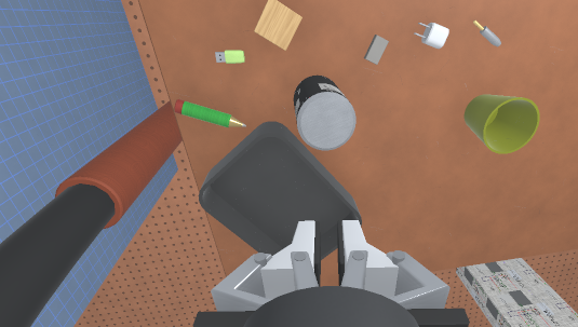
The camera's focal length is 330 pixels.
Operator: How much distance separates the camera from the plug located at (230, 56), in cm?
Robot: It's 44.9 cm away.
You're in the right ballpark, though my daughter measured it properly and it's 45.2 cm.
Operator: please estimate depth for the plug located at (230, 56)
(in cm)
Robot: The answer is 45.2 cm.
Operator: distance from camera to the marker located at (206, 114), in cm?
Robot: Depth: 47.2 cm.
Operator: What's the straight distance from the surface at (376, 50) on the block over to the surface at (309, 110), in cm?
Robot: Straight line: 15.7 cm.
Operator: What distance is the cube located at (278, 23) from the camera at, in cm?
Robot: It's 40.8 cm away.
